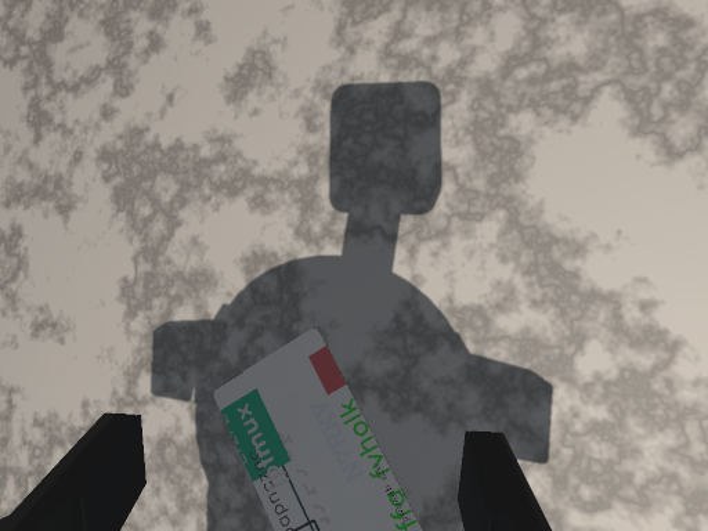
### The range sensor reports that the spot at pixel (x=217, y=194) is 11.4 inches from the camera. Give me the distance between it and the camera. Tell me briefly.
Depth: 11.4 inches.

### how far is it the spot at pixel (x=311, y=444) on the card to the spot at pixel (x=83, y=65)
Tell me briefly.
I get 9.7 inches.

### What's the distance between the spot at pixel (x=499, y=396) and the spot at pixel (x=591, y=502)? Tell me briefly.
It comes to 2 inches.

